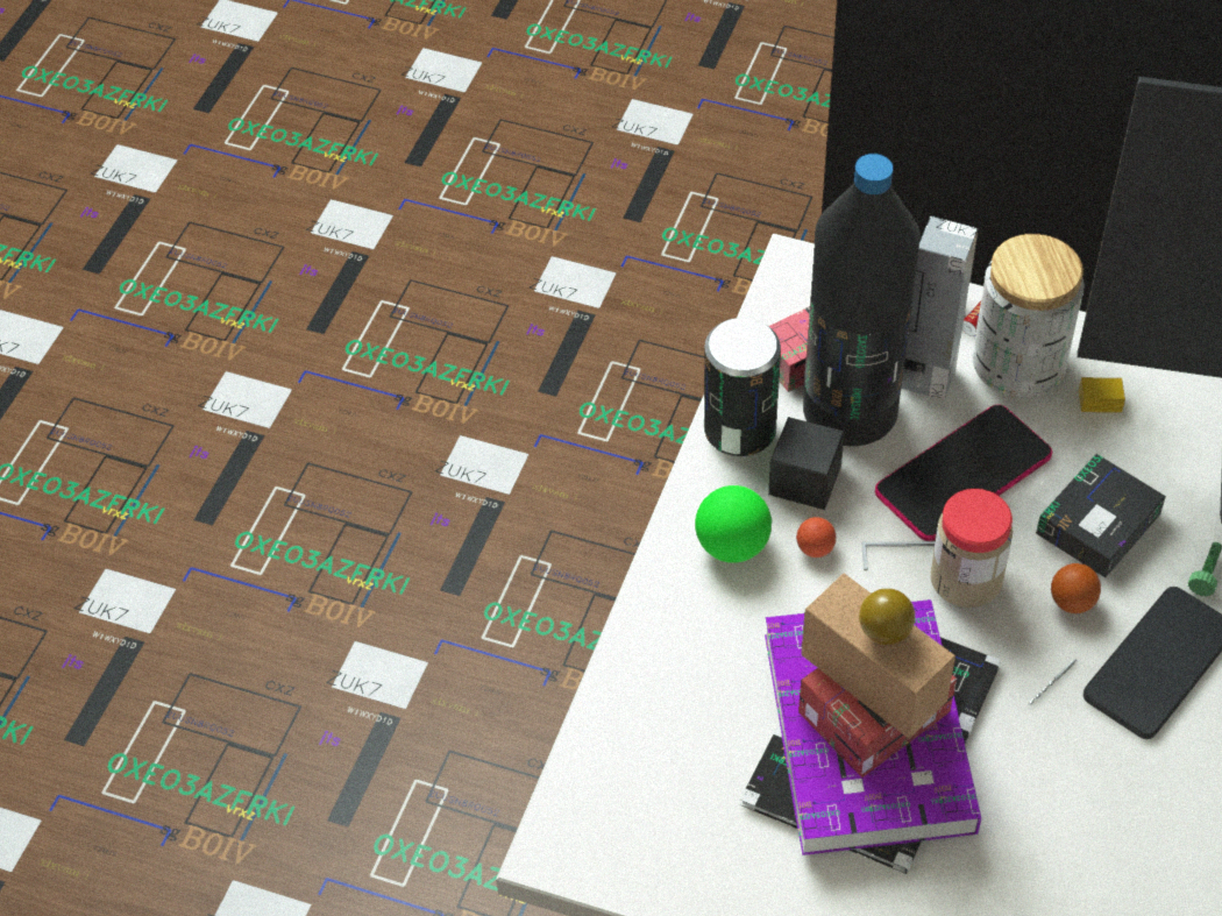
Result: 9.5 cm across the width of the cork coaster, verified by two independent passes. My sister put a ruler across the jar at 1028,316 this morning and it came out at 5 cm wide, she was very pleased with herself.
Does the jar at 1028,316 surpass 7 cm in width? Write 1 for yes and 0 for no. 0
